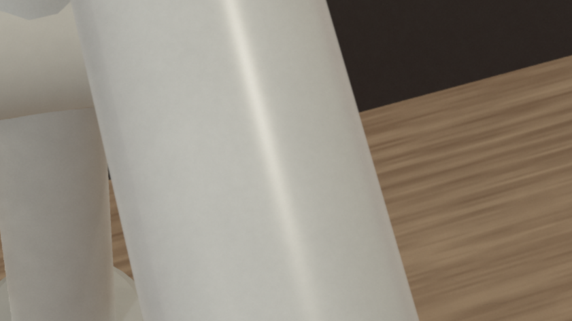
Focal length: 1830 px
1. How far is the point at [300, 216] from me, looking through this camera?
0.258 m
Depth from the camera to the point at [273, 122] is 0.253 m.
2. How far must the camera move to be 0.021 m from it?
0.232 m
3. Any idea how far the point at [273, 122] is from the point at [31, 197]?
0.34 m
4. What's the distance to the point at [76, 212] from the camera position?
0.594 m
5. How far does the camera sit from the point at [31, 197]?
0.583 m
